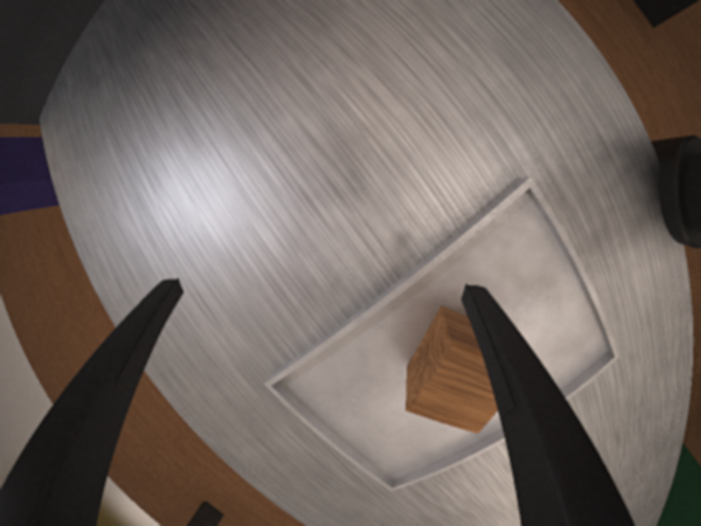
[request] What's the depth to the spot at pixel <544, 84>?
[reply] approximately 13.1cm
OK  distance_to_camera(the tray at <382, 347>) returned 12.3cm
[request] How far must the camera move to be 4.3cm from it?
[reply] 8cm
